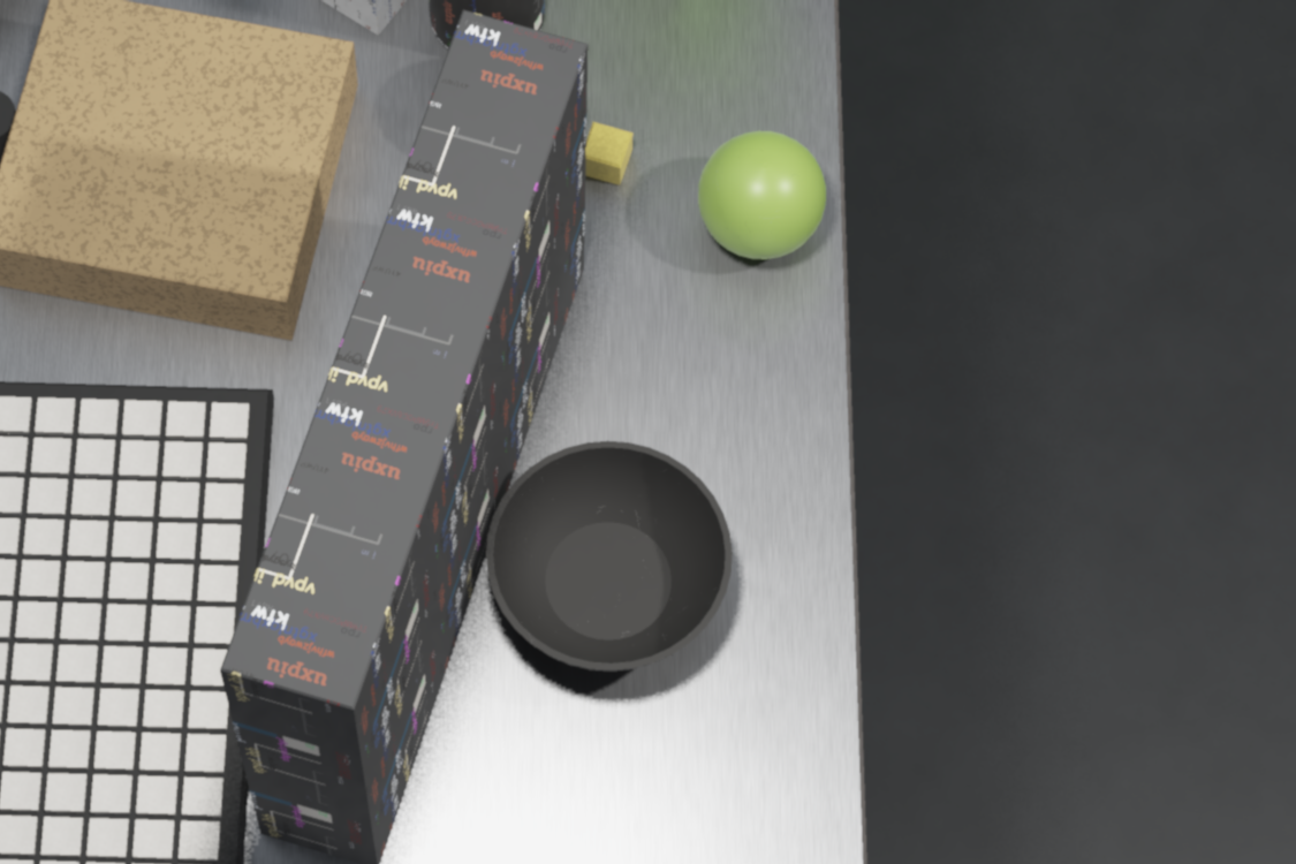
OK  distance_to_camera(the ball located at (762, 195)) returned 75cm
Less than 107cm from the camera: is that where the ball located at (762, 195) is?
Yes.
